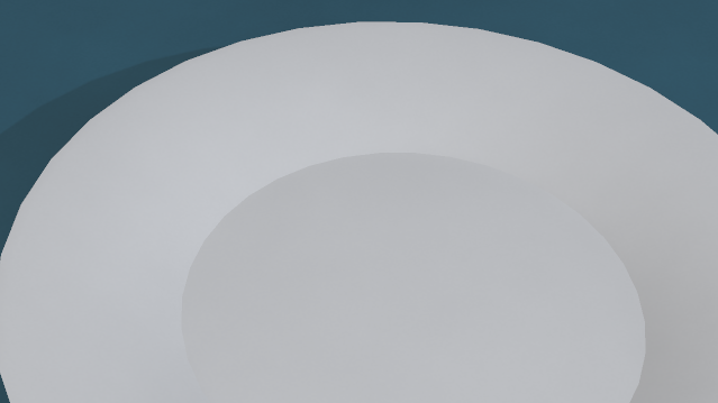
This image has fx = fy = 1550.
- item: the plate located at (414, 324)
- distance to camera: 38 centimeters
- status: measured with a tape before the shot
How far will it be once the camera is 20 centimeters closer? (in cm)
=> 18 centimeters
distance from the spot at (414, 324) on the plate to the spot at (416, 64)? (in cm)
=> roughly 9 centimeters
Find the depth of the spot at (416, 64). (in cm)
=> roughly 44 centimeters
